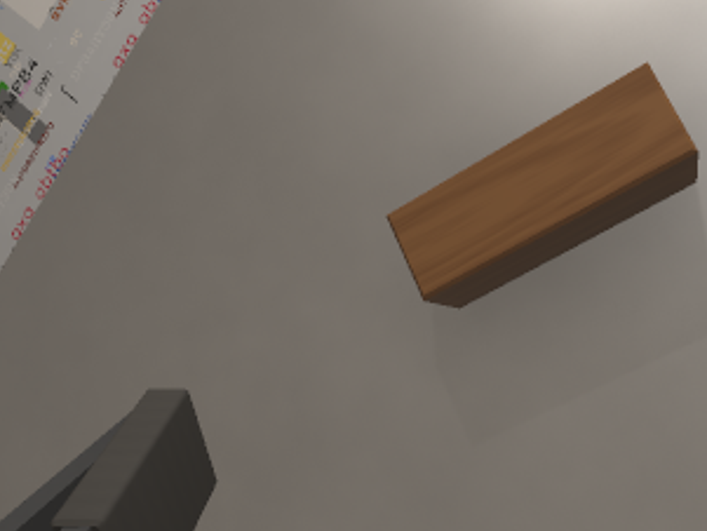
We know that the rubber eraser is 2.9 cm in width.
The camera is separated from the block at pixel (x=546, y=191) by 19.4 cm.
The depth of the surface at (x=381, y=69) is 27.7 cm.
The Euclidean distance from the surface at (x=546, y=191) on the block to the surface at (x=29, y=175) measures 135.8 cm.
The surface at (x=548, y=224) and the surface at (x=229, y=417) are 17.2 cm apart.
